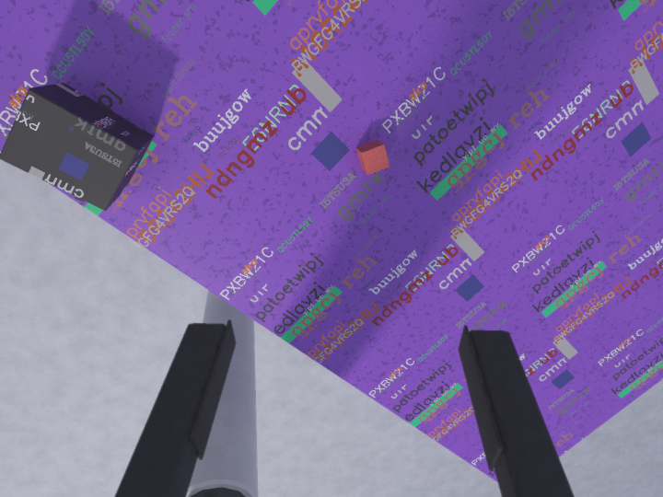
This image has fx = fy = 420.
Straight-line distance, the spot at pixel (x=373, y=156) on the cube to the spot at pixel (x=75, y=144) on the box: 19.3 cm.
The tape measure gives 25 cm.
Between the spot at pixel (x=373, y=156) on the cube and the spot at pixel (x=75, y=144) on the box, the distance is 25 cm.
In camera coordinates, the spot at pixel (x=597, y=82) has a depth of 43.5 cm.
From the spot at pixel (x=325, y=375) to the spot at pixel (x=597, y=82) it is 180.3 cm.
